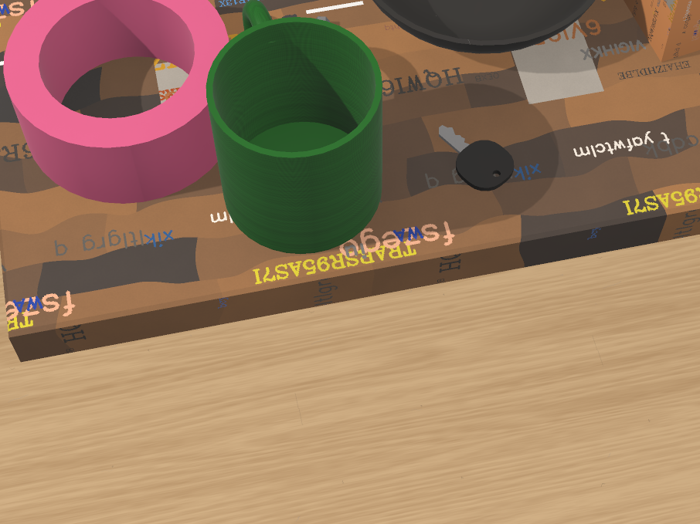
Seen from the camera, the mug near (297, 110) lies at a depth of 721 mm.
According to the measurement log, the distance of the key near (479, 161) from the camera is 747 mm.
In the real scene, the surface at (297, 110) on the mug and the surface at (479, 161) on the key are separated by 100 mm, point to point.
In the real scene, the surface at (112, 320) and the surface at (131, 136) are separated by 92 mm, point to point.
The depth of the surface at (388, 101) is 772 mm.
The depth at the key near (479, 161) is 747 mm.
